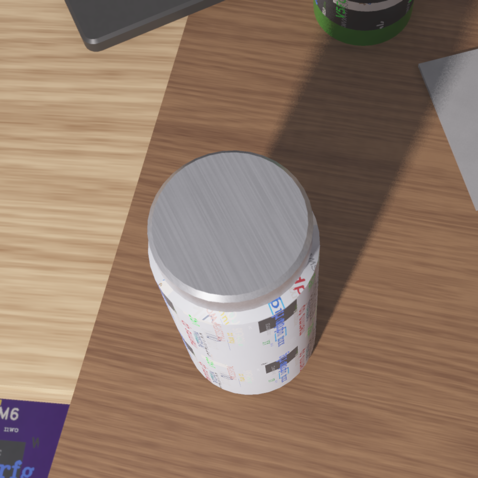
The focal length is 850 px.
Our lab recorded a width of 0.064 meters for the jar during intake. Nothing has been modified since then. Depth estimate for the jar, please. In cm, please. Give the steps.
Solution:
Real span = 6.4 cm, as given
Endpoints: (154, 276), (318, 268)
Apparent span = √((318 - 154)² + (276 - 268)²) = 164 px
Depth = focal length × real span / apparent span = 850 × 6.4 / 164 = 33.2 cm
